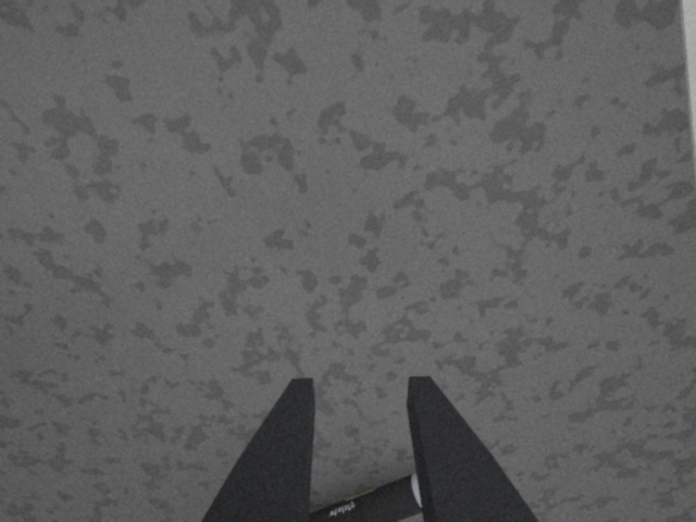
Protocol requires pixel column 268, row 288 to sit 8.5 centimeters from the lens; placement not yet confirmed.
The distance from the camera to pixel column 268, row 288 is 15.9 centimeters.
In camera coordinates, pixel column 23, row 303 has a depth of 16.2 centimeters.
